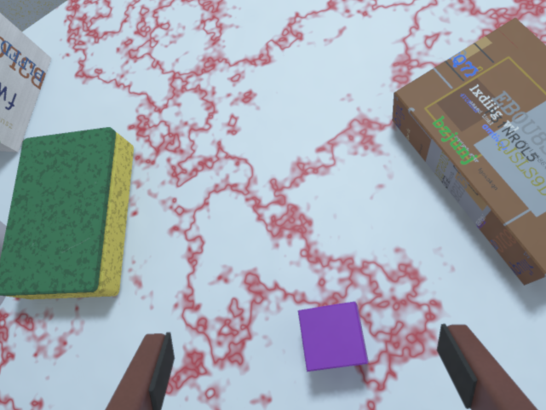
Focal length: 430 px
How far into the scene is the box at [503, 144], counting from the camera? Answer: 0.201 metres
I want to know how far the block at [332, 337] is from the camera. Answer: 0.196 metres
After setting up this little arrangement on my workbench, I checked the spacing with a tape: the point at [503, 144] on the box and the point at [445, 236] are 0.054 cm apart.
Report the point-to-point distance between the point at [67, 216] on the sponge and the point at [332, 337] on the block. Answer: 0.166 metres
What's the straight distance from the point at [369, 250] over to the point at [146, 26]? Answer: 0.233 metres
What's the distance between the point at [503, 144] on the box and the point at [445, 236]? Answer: It looks closer to 0.054 metres, so I'd double-check that 0.054 cm.
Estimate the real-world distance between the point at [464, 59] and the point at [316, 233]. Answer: 0.119 metres
